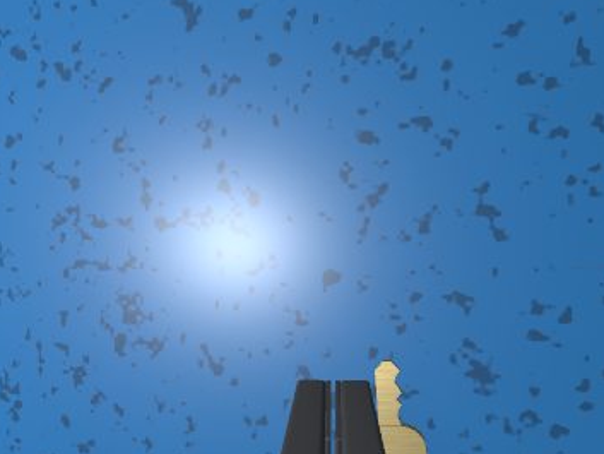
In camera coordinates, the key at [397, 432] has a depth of 130 millimeters.
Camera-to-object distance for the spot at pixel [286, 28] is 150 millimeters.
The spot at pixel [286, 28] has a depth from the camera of 150 millimeters.
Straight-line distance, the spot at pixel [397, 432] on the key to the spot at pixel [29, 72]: 184 millimeters.
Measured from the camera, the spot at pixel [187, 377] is 149 millimeters away.
